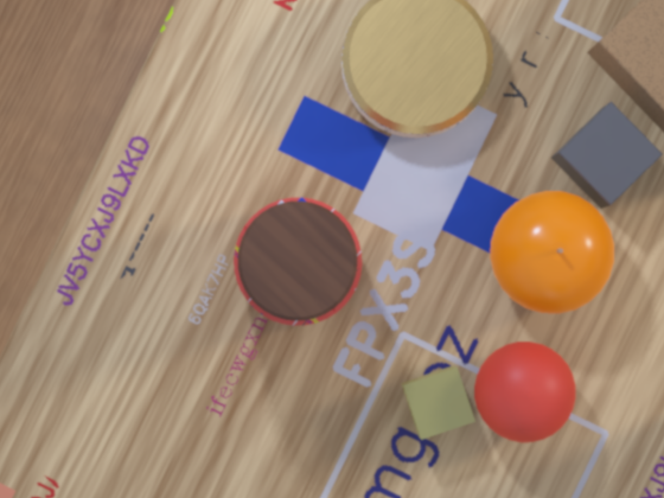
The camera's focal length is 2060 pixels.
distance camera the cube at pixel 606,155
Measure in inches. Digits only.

45

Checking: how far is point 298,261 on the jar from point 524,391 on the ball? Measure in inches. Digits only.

6

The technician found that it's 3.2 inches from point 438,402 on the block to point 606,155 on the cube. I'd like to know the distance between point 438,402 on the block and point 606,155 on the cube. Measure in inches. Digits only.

3.2

